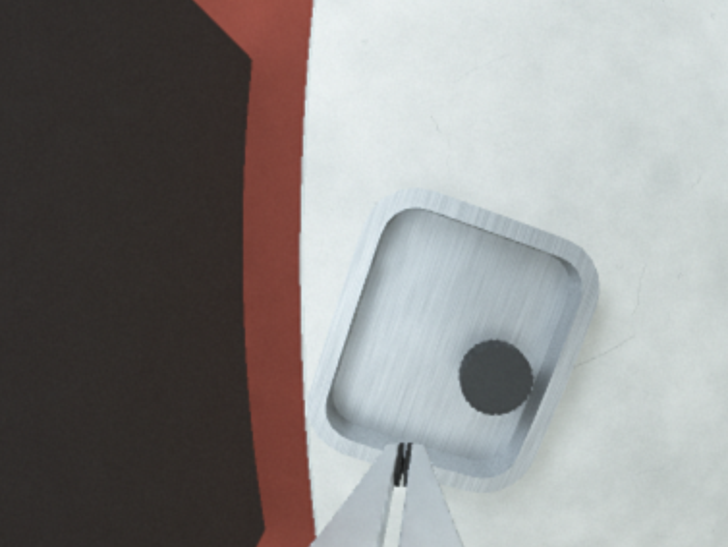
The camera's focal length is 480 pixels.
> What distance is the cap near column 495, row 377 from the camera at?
That's 6.6 inches.
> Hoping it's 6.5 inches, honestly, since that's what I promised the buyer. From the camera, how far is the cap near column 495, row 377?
Maybe 6.6 inches.
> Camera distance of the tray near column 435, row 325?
Roughly 7.1 inches.
